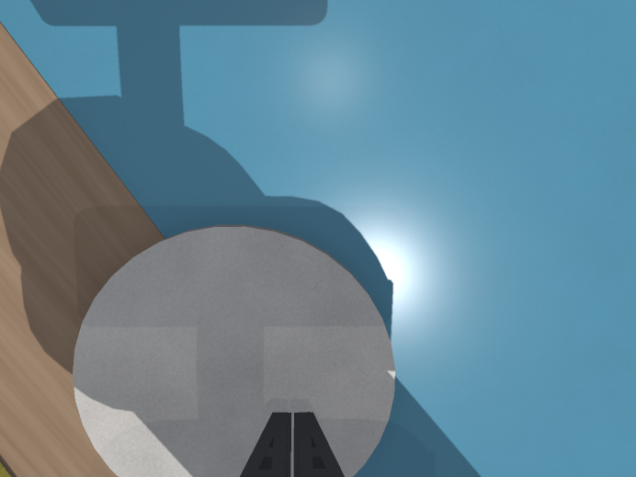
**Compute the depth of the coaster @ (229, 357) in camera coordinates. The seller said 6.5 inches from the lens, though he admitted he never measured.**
Approximately 5.4 inches.

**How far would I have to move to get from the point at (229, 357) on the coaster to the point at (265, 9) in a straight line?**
Approximately 3.9 inches.

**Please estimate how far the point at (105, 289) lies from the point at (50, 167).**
Approximately 1.5 inches.

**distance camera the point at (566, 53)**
Approximately 5.1 inches.

